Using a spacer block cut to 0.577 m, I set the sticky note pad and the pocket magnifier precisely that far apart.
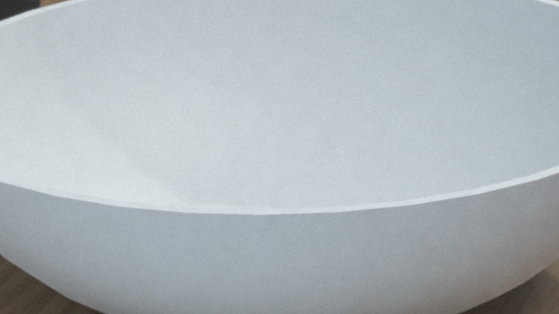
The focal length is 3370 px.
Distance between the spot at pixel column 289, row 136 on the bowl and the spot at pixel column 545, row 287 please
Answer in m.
0.088 m

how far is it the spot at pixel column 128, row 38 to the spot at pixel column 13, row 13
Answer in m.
0.098 m

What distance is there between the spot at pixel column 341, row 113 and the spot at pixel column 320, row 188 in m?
0.022 m

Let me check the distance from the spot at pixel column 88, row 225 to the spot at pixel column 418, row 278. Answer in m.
0.068 m

